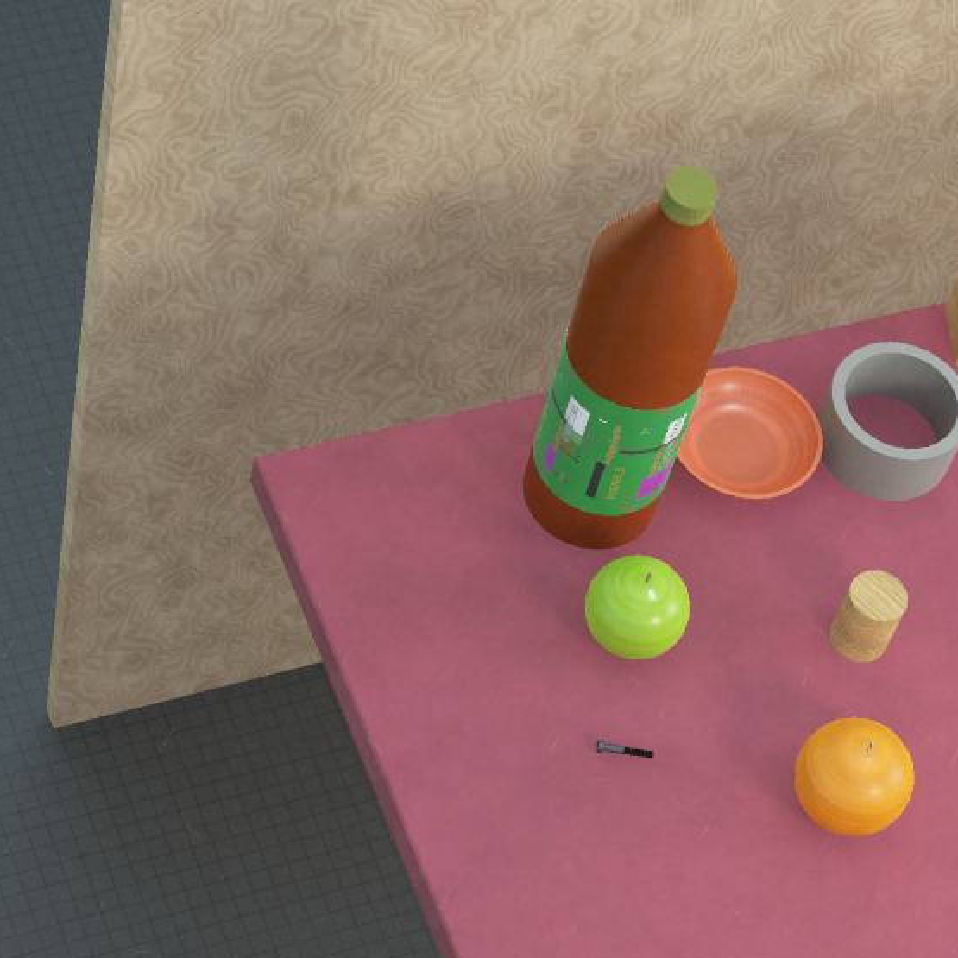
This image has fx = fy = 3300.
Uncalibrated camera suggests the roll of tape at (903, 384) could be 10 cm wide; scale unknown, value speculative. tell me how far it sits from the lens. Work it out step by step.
True size ≈ 9.1 cm
Edge pixels: (829, 390), (955, 453)
Size in the image = √((955 - 829)² + (453 - 390)²) = 141 px
Distance = focal length · true size / size in the image = 3300 · 9.1 / 141 = 213.0 cm
